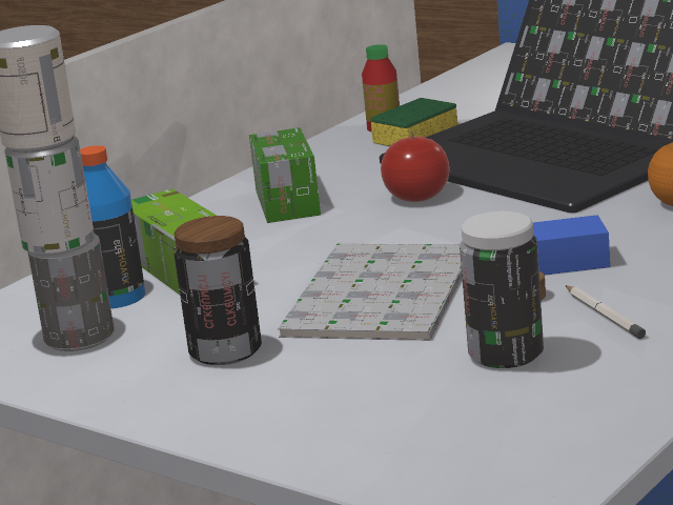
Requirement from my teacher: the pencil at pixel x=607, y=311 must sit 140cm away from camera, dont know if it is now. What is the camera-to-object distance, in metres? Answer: 1.67
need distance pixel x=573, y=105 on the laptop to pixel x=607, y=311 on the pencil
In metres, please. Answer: 0.62
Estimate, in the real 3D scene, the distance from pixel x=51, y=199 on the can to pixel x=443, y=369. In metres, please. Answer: 0.42
